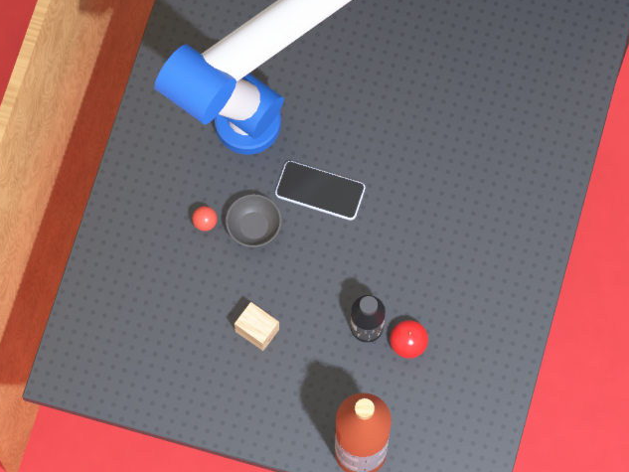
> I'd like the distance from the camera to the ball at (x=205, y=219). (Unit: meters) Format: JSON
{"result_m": 3.96}
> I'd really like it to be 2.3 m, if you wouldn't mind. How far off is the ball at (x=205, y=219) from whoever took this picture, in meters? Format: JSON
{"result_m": 3.96}
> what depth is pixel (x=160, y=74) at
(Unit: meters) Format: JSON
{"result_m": 3.59}
